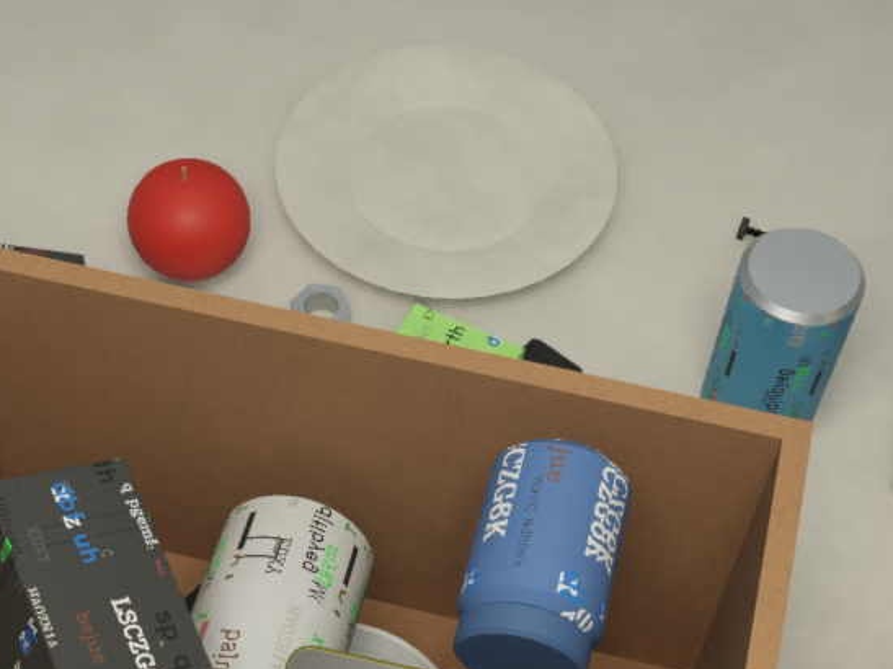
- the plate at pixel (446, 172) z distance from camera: 109.8cm
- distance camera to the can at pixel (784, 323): 89.8cm
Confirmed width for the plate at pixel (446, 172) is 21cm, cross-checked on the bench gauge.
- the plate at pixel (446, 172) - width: 21cm
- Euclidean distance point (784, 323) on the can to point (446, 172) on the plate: 28.4cm
